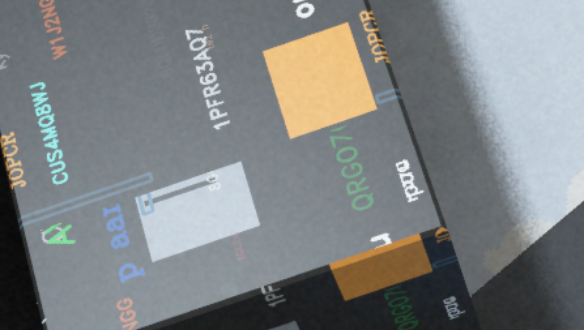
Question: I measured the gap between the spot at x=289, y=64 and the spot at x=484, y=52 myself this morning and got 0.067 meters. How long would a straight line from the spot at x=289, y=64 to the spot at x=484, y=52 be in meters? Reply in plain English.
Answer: The stated value is 0.067 meters.

